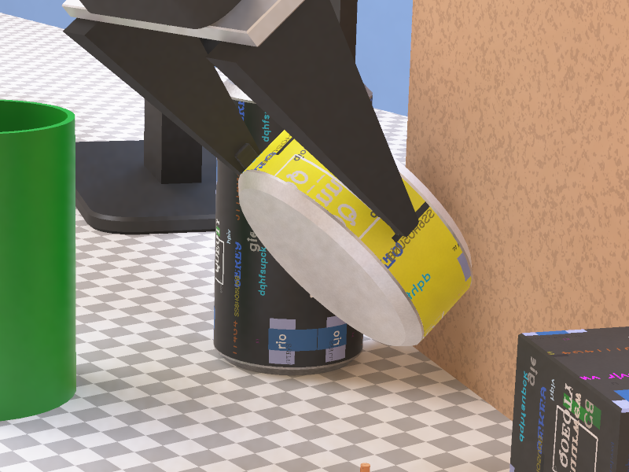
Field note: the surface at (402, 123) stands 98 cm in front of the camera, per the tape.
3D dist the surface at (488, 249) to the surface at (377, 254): 11 cm
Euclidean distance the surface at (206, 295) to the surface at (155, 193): 14 cm
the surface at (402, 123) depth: 98 cm
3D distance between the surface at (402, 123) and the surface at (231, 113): 52 cm
